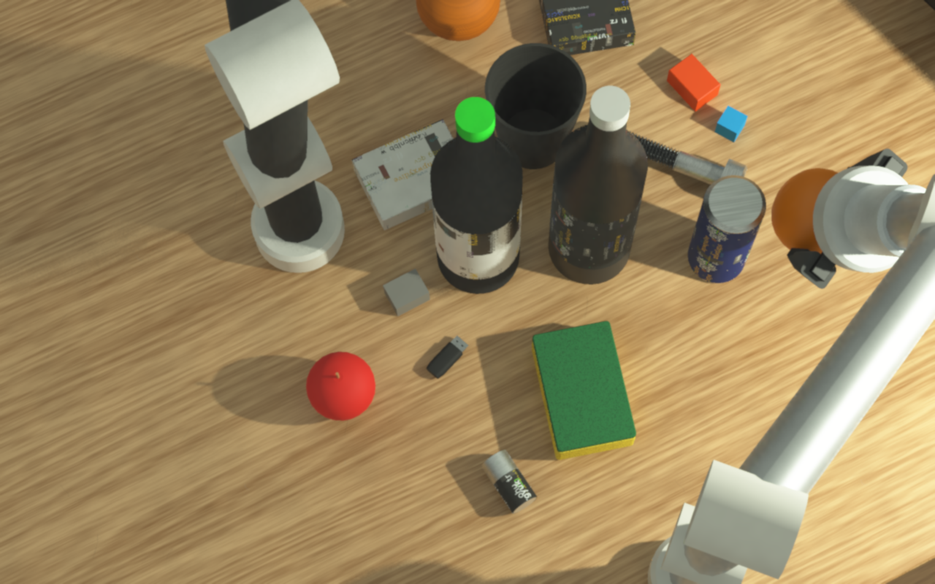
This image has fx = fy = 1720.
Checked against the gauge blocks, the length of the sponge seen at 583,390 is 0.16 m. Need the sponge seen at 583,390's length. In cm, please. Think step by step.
Physical span ≈ 16.0 cm (given)
So the length is 16.0 cm.
